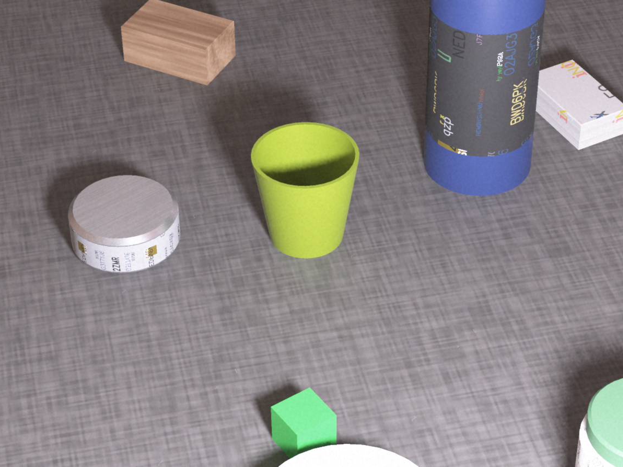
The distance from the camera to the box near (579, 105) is 144 cm.
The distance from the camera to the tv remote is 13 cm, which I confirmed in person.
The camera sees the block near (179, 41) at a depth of 150.1 cm.
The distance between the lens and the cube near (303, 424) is 116.1 cm.
